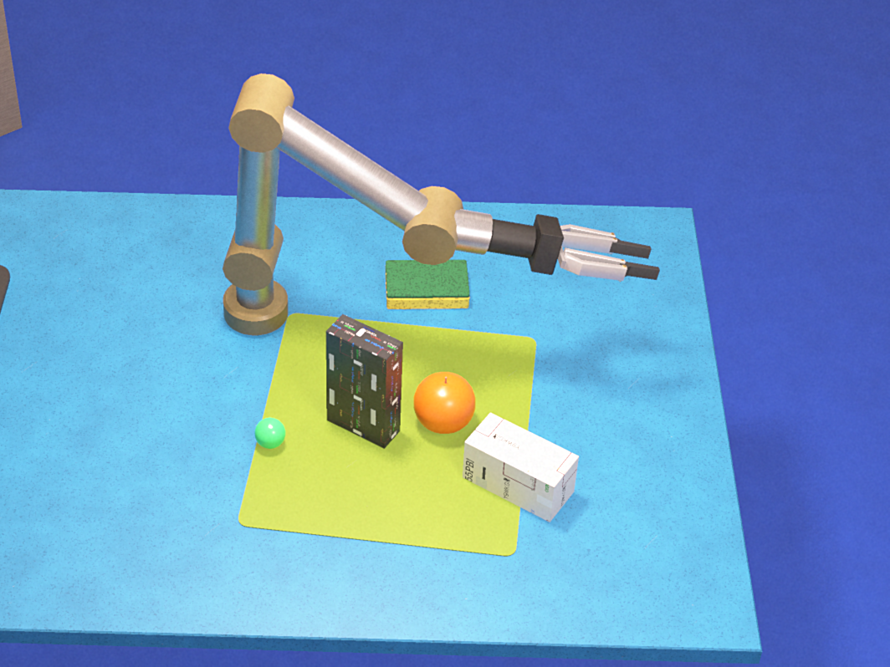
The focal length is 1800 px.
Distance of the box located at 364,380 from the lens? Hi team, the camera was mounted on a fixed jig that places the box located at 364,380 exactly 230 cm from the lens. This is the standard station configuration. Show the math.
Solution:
Depth = 230.0 cm, as given
There's nothing to calculate: the depth is 230.0 cm.
